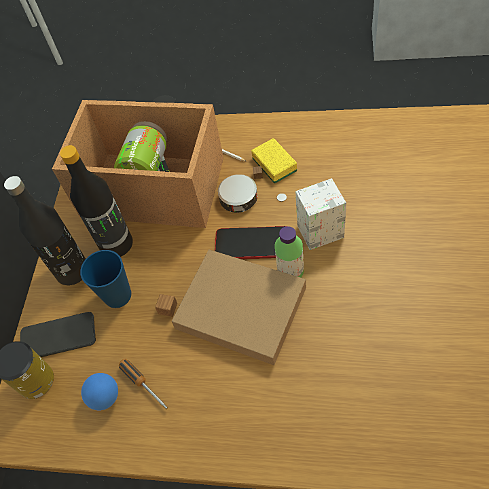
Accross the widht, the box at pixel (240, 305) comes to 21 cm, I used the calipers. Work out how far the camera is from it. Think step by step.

True size = 21.0 cm (from the question)
Opposite edges: (190, 285), (291, 323)
Apparent size = √((291 - 190)² + (323 - 285)²) = 108 px
Focal length ≈ 590 px
Distance from the camera = focal length × true size / apparent size = 590 × 21.0 / 108 = 114.7 cm
